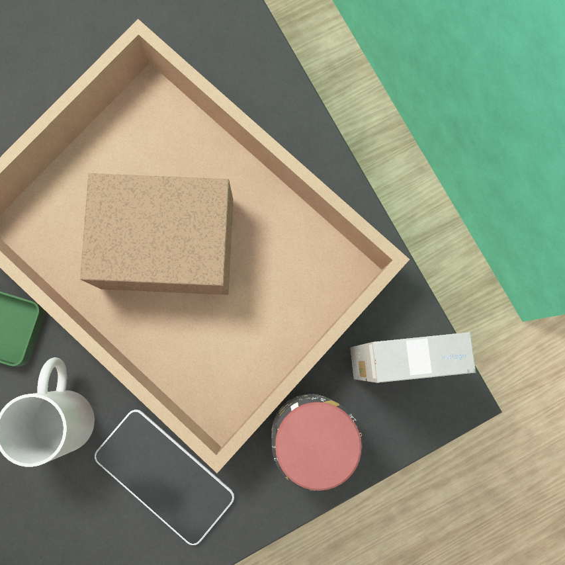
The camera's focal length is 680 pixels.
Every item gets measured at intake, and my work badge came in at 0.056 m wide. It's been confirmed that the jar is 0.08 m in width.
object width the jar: 0.08 m
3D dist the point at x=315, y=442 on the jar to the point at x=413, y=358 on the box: 0.117 m
